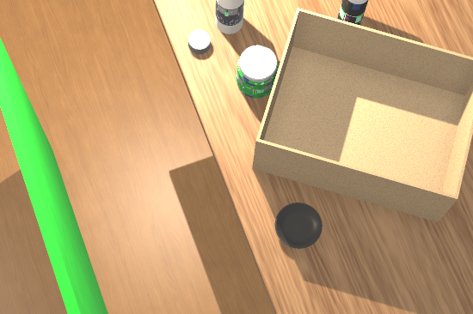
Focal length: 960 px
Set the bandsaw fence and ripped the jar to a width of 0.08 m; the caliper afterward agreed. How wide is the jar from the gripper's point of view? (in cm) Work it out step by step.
Actual size = 8.0 cm (given)
So the width is 8.0 cm.
